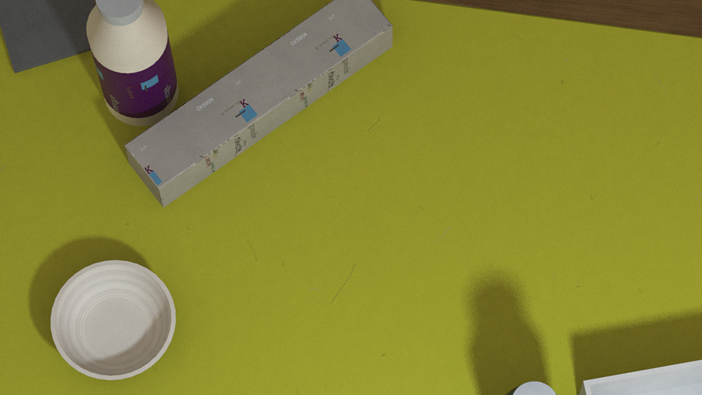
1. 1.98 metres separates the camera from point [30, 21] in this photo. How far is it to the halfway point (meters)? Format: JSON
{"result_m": 0.99}
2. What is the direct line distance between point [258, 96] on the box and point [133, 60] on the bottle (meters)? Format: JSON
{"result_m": 0.12}
